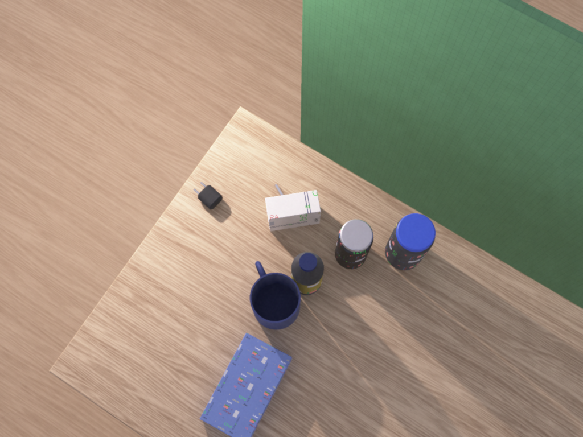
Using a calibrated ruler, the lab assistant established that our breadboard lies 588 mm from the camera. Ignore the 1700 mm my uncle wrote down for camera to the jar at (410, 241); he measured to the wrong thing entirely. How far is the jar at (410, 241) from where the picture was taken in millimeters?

The depth is 1198 mm.

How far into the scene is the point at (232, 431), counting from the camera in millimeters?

I'd estimate 1221 mm.

